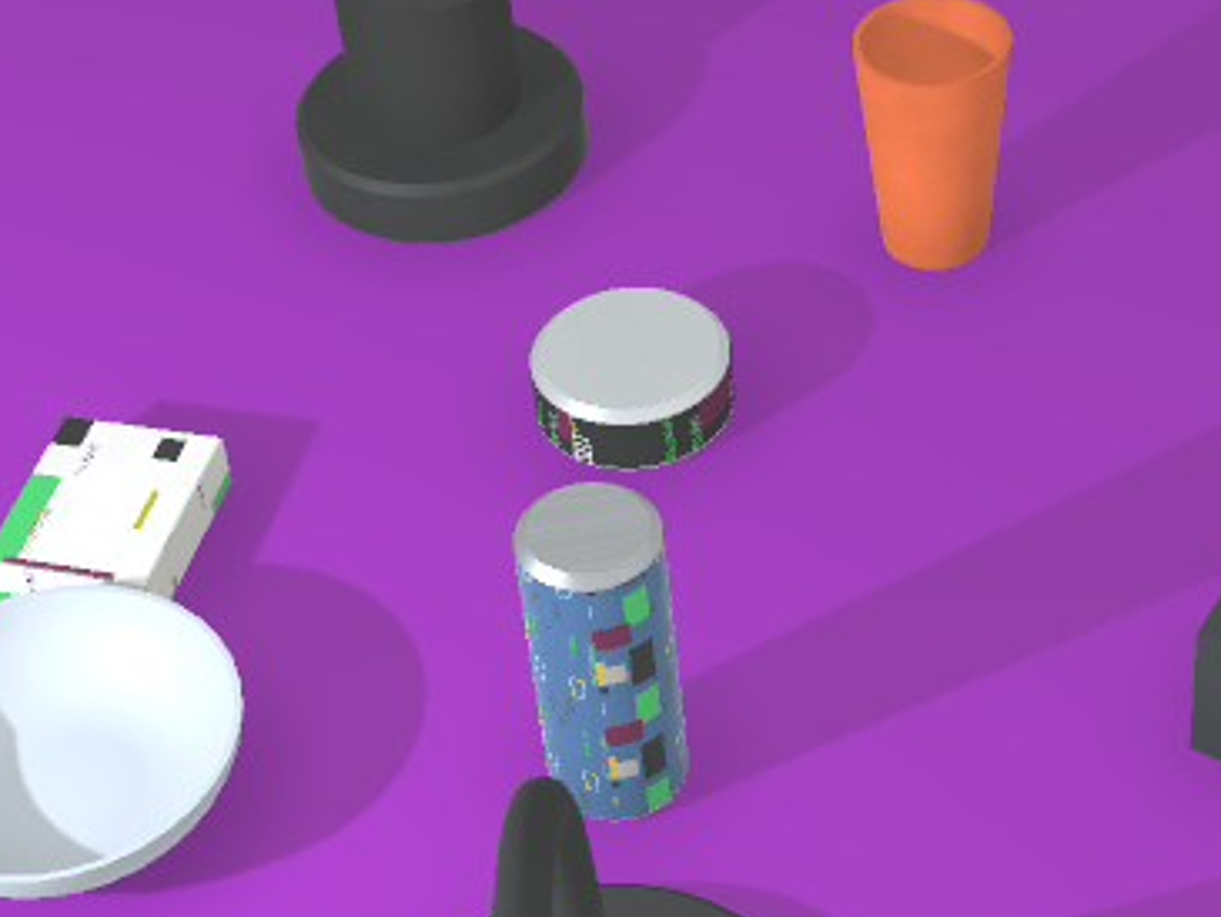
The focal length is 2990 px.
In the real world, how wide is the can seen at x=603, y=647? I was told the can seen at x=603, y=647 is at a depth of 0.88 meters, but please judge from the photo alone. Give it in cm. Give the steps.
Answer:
Depth ≈ 106.3 cm
Opposite edges: (534, 662), (673, 640)
Size in pixels = √((673 - 534)² + (662 - 640)²) = 141 px
Real size = depth × size in pixels / focal length = 106.3 × 141 / 2990 = 5.0 cm
